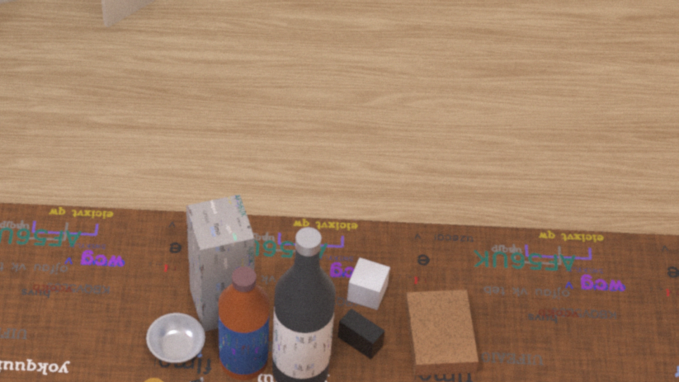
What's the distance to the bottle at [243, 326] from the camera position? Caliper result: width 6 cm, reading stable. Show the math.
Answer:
True size ≈ 6.0 cm (as stated)
Edges: (219, 323), (268, 323)
Apparent size = 268 - 219 = 49 px
Focal length ≈ 1570 px
Distance from the camera = focal length * true size / apparent size = 1570 * 6.0 / 49 = 192.2 cm
